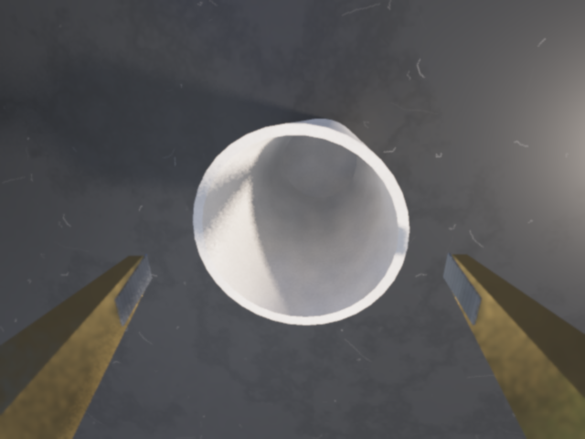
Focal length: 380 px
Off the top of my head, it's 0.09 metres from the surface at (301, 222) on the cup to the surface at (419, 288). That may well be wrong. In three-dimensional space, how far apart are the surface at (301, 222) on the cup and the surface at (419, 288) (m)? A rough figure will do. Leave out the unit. 0.1
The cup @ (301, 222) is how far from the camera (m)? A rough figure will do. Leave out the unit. 0.19
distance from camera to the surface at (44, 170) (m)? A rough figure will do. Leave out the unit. 0.24
